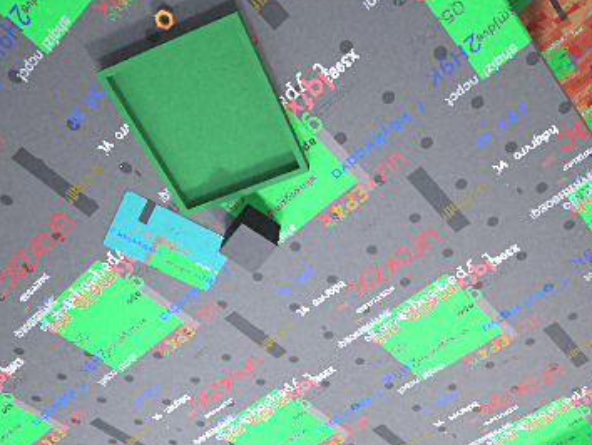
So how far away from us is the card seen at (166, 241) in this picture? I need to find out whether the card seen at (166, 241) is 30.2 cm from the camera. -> About 41.3 cm
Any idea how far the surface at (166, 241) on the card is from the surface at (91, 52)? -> About 13.9 cm
